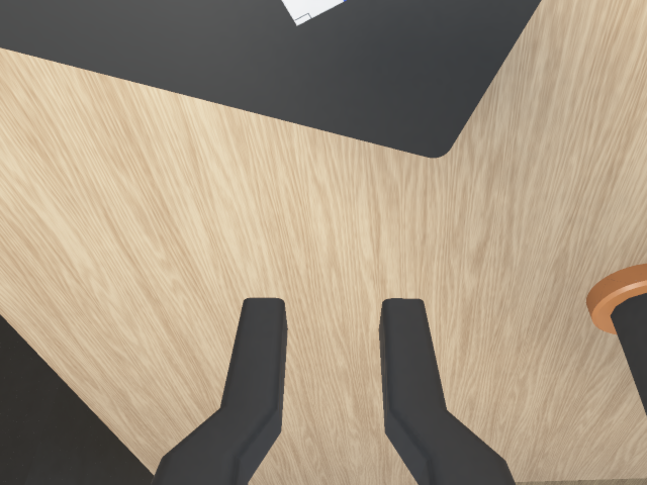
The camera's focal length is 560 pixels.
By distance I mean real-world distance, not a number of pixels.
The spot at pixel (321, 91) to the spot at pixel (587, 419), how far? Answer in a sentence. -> The 3D distance between the spot at pixel (321, 91) and the spot at pixel (587, 419) comes to 61.2 centimeters.
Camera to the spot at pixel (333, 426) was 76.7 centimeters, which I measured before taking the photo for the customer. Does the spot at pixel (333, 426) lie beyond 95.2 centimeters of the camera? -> no
